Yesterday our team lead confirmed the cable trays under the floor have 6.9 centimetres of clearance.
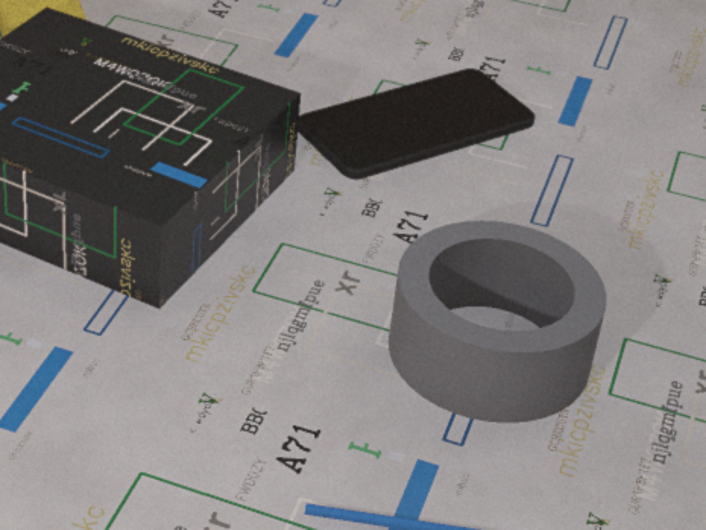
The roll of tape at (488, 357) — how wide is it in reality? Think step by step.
Depth ≈ 80.4 cm
Edge pixels: (393, 304), (597, 338)
Size in the image = √((597 - 393)² + (338 - 304)²) = 207 px
Focal length ≈ 1570 px
Actual size = depth · size in the image / focal length = 80.4 · 207 / 1570 = 10.6 cm
